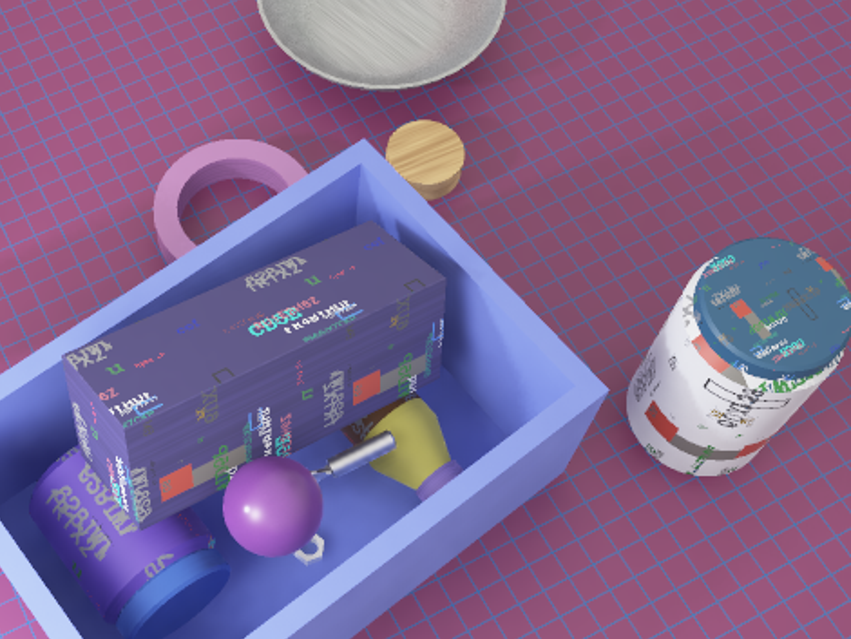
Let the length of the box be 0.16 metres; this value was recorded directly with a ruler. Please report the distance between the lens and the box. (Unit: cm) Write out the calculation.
Actual size = 16.0 cm (from the question)
Edges: (82, 452), (435, 271)
Apparent size = sqrt((435 - 82)^2 + (452 - 271)^2) = 397 px
Focal length: about 1270 px
Distance = focal length * actual size / apparent size = 1270 * 16.0 / 397 = 51.2 cm
